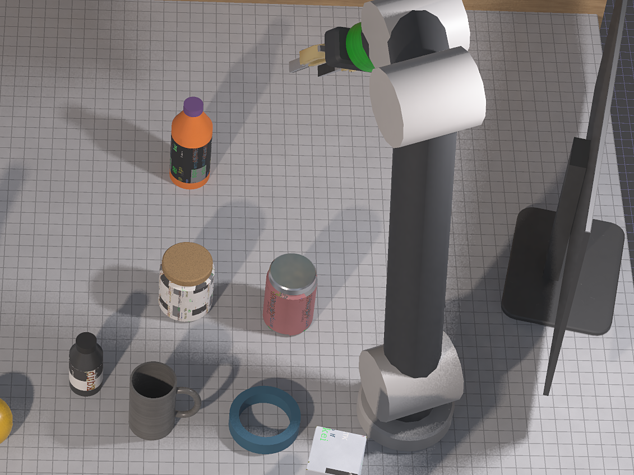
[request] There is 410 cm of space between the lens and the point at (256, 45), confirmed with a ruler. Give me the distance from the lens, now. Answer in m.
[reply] 4.1 m.
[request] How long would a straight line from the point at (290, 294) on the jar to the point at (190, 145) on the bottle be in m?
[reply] 0.31 m.
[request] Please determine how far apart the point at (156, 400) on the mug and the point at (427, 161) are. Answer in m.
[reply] 0.56 m.
